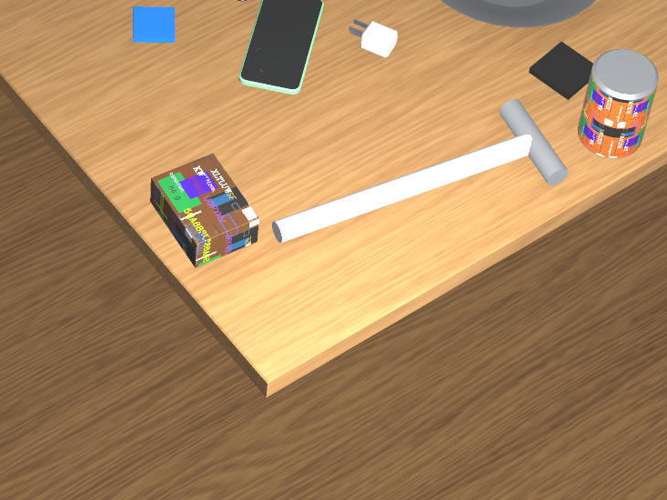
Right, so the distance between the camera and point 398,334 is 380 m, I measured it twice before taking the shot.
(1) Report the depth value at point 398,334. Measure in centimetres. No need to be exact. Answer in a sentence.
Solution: Roughly 375 cm. The 380 m figure must have the wrong number or unit.
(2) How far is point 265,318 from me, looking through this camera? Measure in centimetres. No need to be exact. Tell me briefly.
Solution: 262 cm from the camera.
